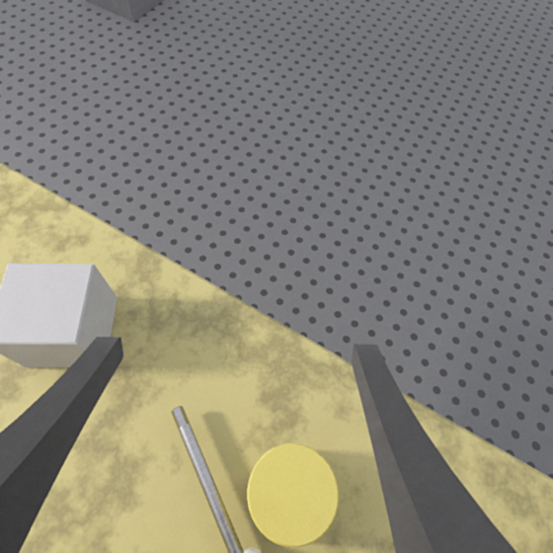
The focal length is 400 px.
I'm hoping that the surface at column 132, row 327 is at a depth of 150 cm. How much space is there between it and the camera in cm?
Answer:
23.7 cm.
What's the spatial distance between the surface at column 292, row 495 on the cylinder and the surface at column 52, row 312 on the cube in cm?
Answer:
14 cm.
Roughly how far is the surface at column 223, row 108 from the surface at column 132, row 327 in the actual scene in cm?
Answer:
116.4 cm.
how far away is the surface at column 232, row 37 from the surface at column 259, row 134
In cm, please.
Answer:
48 cm.
